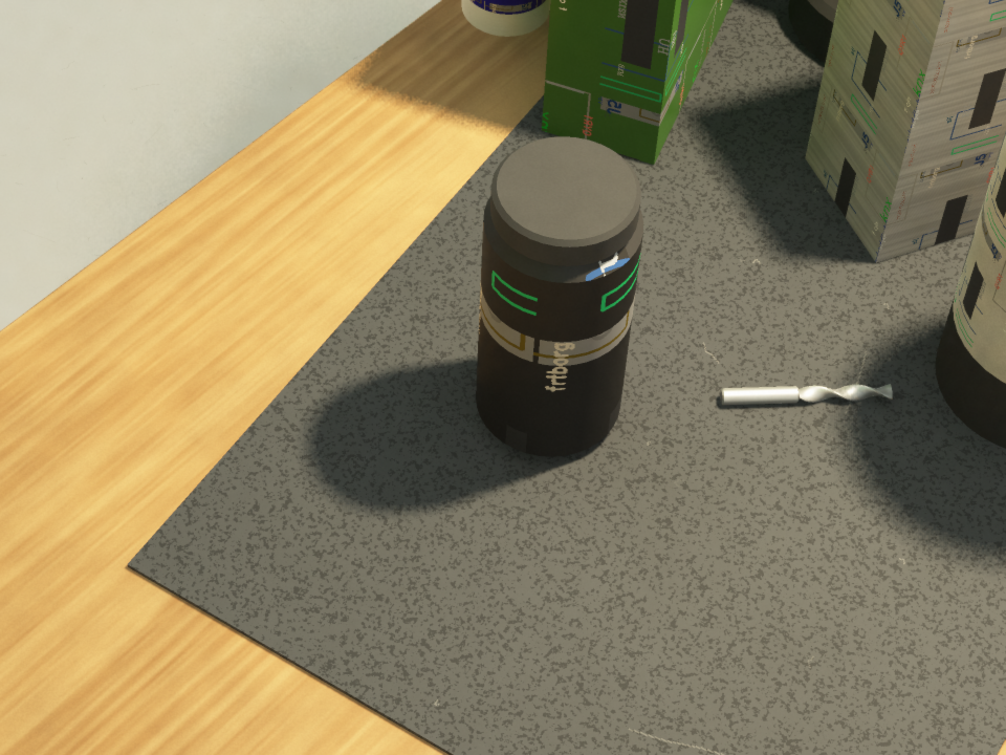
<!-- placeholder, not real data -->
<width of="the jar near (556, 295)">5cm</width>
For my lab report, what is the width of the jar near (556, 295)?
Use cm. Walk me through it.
Distance from the camera: about 85.8 cm
Edge pixels: (480, 292), (633, 300)
Apparent span = sqrt((633 - 480)^2 + (300 - 292)^2) = 153 px
Focal length: about 2140 px
Physical span = distance from the camera * apparent span / focal length = 85.8 * 153 / 2140 = 6.1 cm
